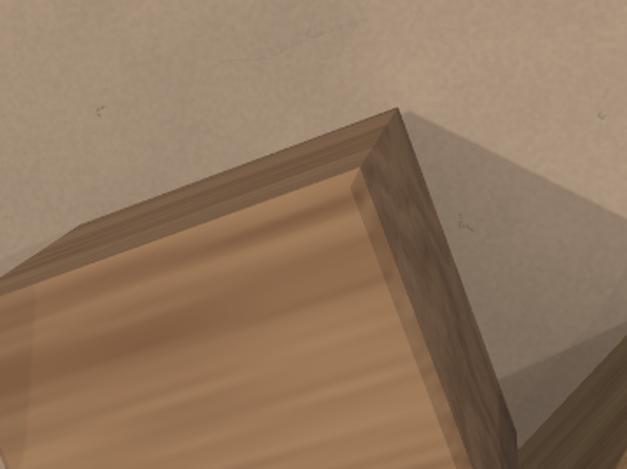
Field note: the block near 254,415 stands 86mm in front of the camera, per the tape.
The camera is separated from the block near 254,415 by 86mm.
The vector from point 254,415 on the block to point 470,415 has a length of 18mm.
